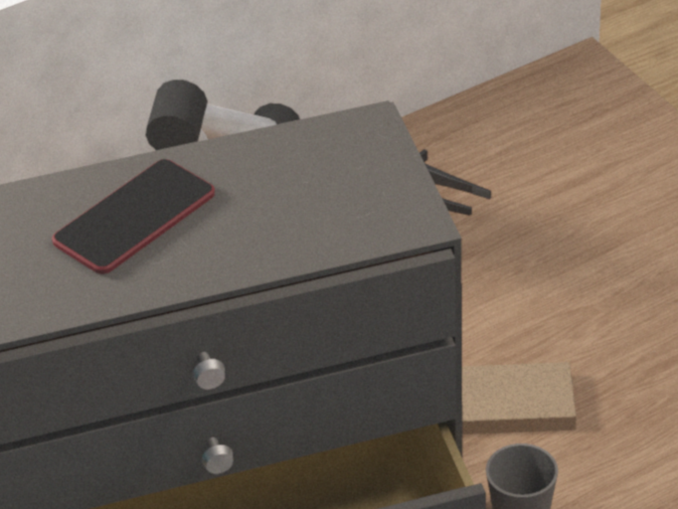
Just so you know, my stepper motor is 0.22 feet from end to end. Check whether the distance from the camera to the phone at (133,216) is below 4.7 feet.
No
